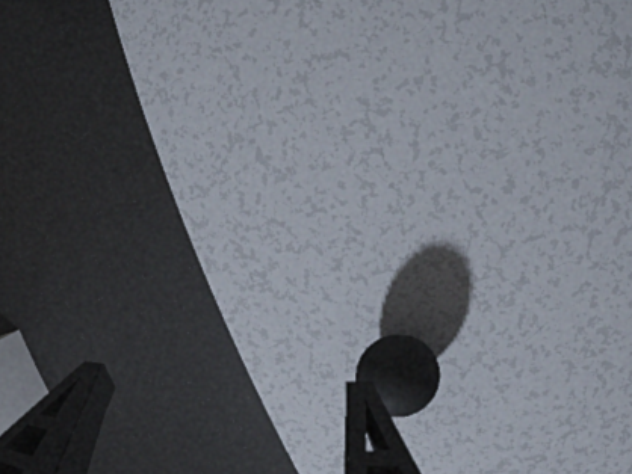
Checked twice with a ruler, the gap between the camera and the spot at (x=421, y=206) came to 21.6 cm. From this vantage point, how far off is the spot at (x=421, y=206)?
From what you told me, 21.6 cm.
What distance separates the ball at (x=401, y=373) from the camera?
20 cm.
